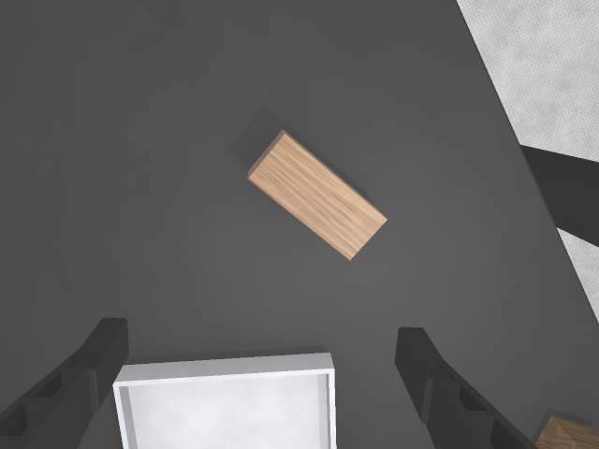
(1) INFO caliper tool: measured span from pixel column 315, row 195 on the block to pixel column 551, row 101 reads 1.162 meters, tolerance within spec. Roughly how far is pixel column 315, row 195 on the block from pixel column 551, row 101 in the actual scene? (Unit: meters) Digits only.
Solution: 1.162
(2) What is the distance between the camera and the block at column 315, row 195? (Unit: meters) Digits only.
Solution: 0.293
